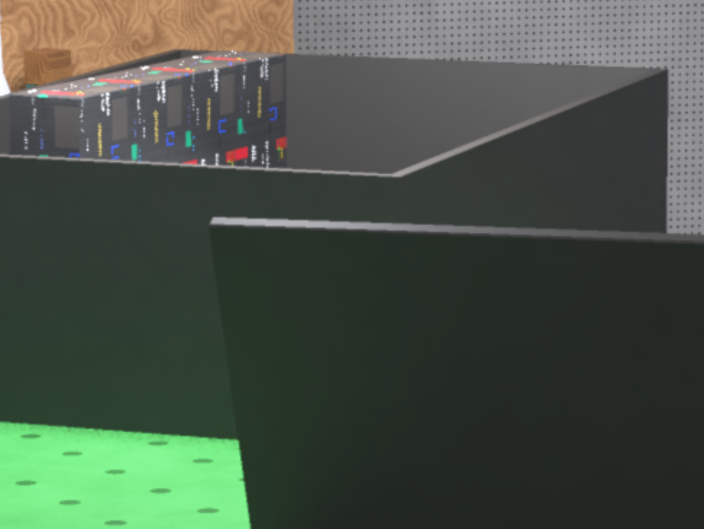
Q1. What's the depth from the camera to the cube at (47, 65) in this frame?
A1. 320 cm

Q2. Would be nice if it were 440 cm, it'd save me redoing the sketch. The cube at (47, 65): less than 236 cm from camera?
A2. no

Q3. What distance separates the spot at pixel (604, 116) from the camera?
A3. 272 cm

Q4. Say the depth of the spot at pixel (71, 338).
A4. 241 cm

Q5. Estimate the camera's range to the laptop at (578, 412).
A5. 193 cm

